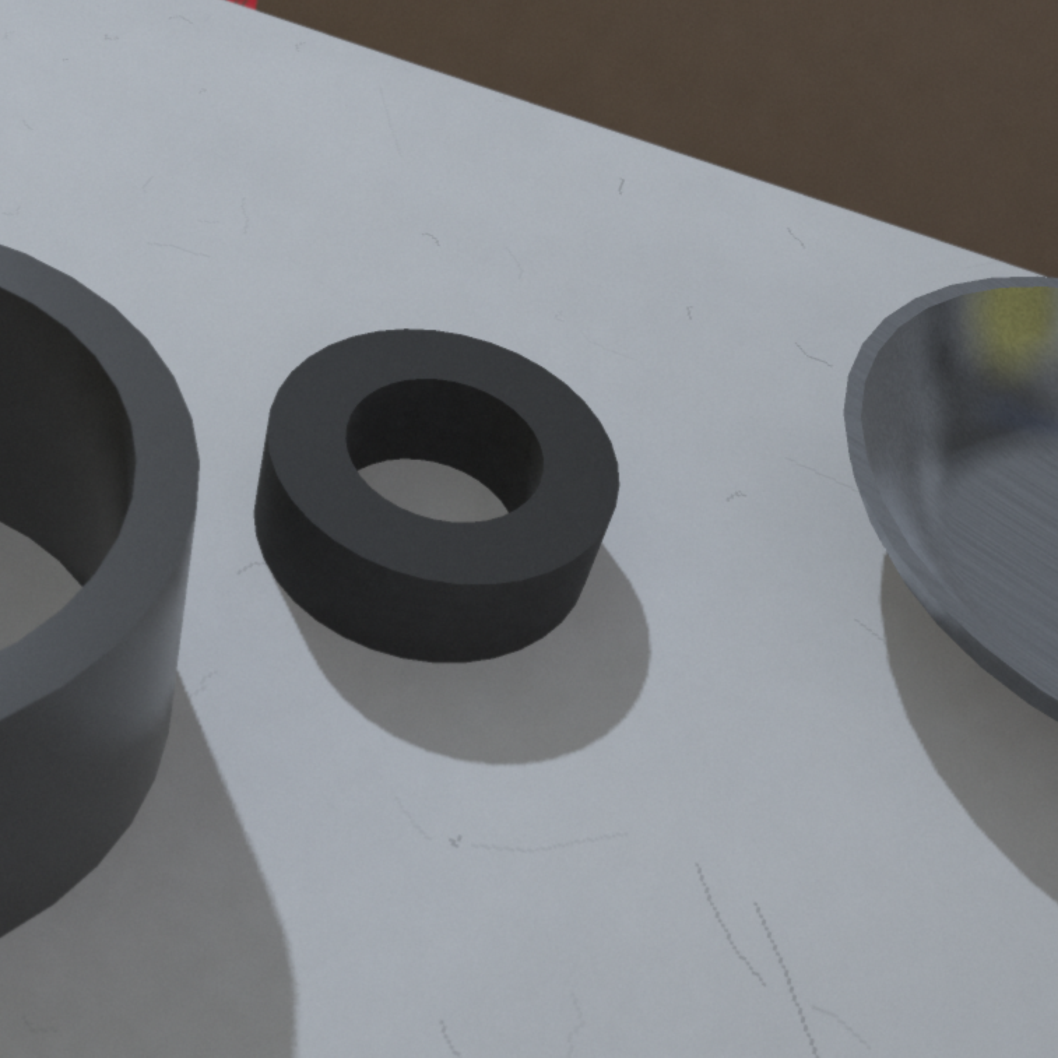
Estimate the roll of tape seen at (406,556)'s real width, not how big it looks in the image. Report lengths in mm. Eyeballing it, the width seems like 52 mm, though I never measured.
Approx. 54 mm

